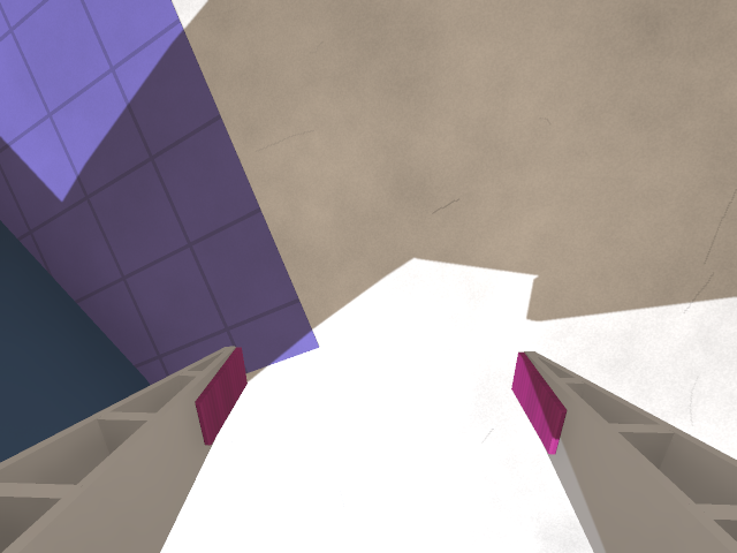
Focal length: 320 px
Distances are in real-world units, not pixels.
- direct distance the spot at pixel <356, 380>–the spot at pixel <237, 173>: 4 in.
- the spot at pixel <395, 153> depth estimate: 5 in.
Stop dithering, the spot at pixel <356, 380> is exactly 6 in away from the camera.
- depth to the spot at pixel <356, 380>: 6 in.
